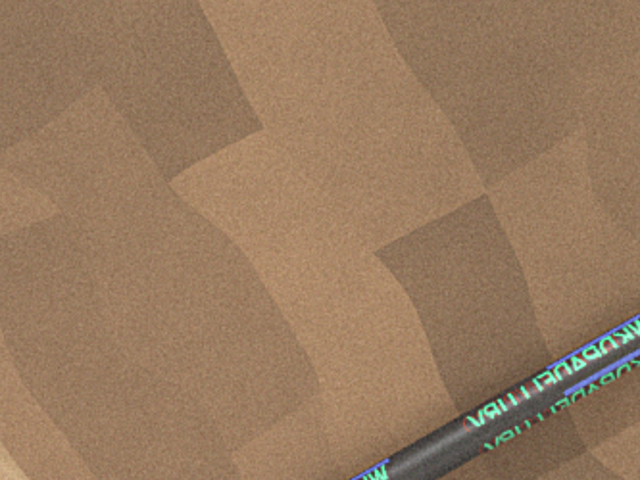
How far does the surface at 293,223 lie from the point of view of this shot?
0.199 m.
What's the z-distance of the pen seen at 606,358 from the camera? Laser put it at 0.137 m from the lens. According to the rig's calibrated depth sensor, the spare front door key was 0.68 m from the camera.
0.137 m.
